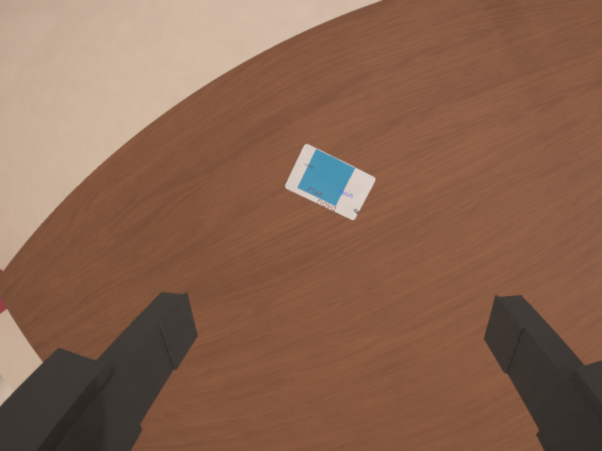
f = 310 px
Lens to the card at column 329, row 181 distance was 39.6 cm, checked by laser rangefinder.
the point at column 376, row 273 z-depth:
42.9 cm
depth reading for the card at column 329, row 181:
39.6 cm
